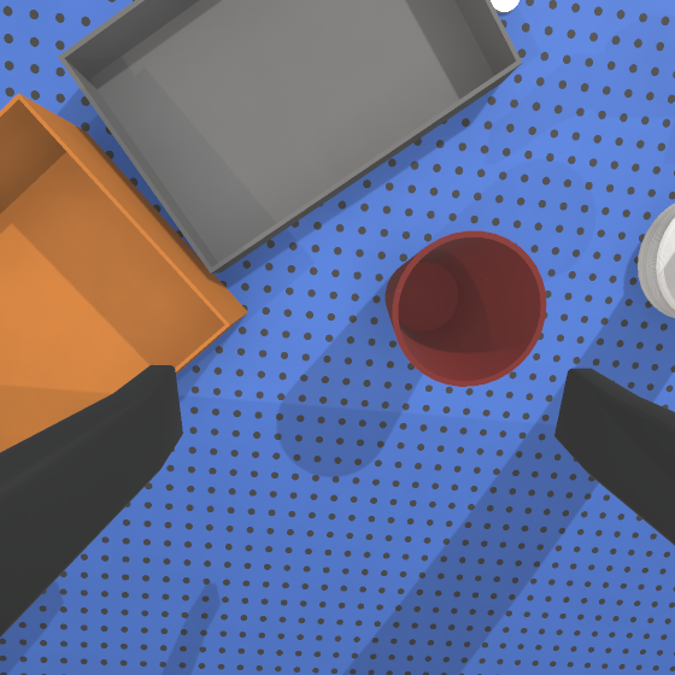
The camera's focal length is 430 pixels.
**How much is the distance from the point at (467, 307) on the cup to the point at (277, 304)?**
Around 130 mm.

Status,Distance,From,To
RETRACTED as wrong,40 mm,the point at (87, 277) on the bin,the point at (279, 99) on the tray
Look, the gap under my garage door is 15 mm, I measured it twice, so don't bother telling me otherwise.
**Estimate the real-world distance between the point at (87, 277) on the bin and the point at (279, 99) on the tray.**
Around 173 mm.

